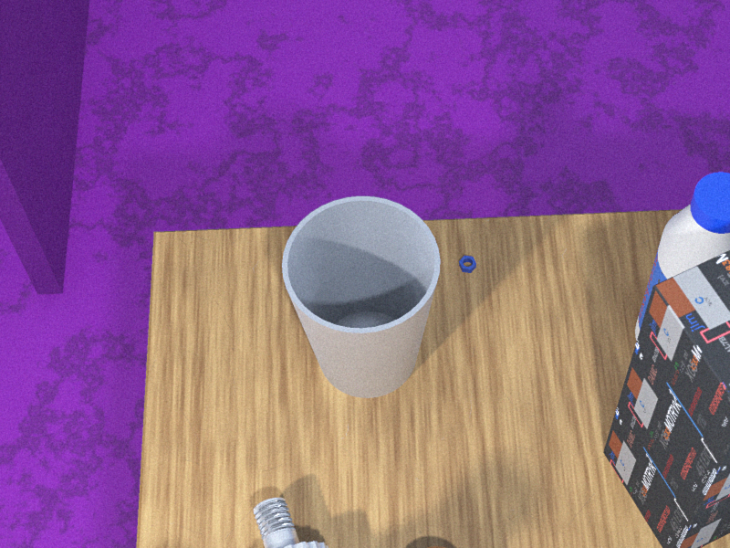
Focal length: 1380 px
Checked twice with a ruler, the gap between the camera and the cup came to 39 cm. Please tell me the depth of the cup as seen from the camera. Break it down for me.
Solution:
Depth ≈ 39.0 cm, as given
So the depth is 39.0 cm.
